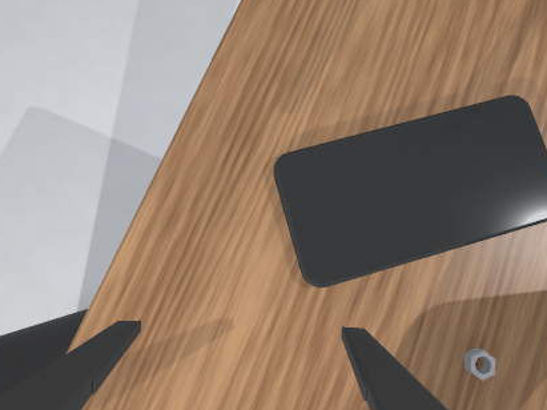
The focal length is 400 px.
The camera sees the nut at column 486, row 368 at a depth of 20.9 centimetres.
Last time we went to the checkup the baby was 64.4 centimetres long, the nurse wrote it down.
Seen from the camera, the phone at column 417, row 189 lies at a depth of 21.5 centimetres.
